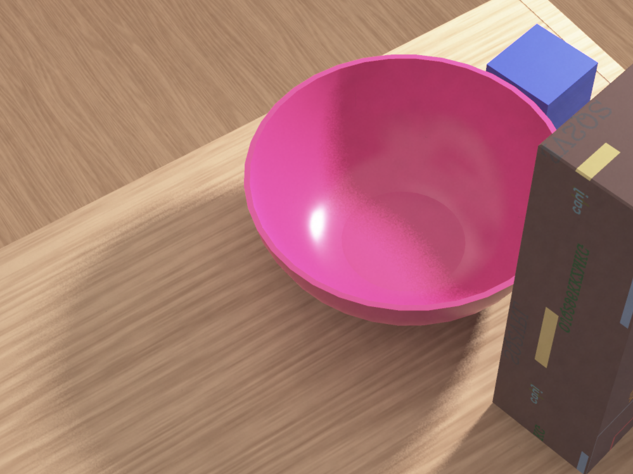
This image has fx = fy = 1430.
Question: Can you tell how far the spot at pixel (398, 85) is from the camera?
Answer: 76.3 cm

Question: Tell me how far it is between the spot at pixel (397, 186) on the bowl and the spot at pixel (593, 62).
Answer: 12.5 cm

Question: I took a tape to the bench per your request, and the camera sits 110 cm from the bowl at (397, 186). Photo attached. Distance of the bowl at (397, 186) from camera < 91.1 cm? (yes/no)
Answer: no

